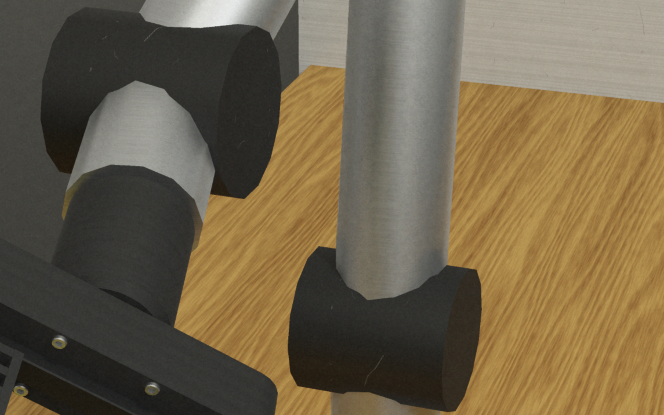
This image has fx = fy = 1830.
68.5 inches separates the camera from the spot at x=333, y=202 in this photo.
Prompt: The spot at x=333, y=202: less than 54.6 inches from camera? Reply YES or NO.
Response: NO

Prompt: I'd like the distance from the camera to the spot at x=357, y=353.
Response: 38.4 inches

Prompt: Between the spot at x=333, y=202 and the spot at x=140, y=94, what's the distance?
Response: 36.8 inches

